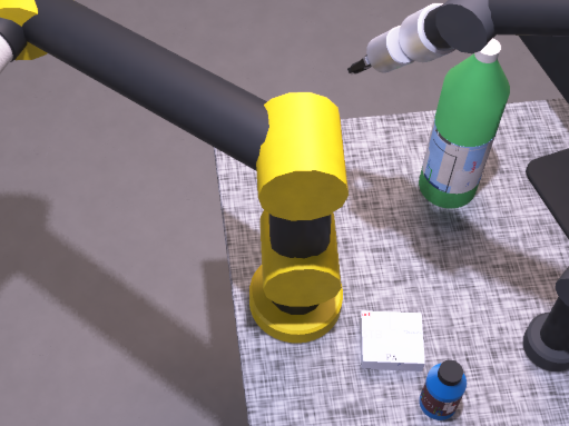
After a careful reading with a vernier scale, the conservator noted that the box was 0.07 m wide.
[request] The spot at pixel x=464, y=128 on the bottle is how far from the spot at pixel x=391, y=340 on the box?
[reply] The direct distance between the spot at pixel x=391, y=340 on the box and the spot at pixel x=464, y=128 on the bottle works out to 0.26 m.
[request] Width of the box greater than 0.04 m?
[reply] yes
